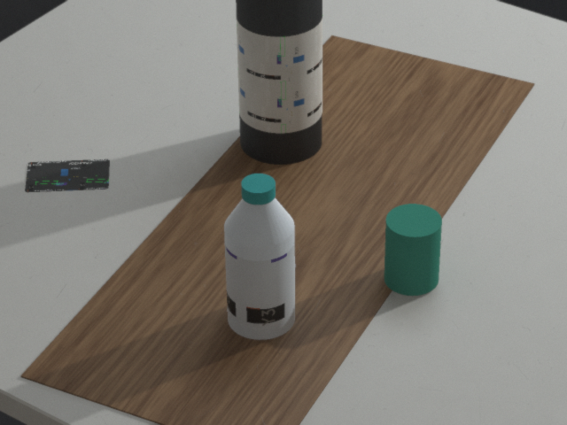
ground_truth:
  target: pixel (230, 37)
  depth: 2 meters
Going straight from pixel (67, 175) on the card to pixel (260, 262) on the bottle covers 0.35 meters.
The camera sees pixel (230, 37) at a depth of 2 meters.
